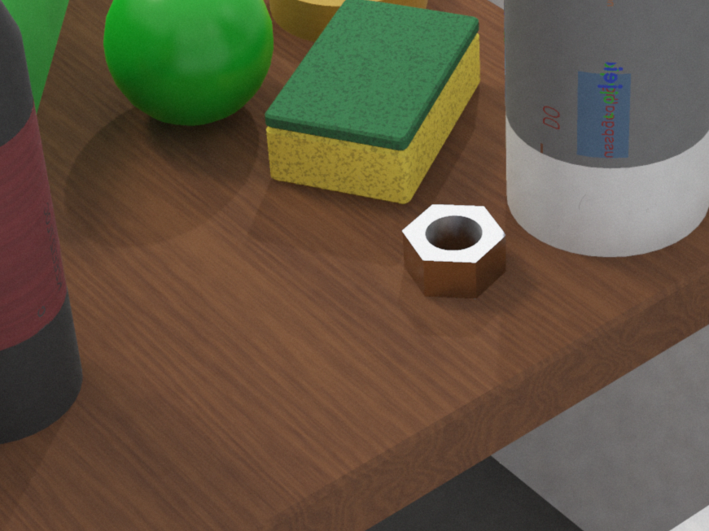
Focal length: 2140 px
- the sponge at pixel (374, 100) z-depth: 0.808 m
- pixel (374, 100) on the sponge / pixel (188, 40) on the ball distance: 0.074 m
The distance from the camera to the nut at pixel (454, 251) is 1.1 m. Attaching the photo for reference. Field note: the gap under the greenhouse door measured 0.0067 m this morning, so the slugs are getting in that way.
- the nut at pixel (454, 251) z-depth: 1.1 m
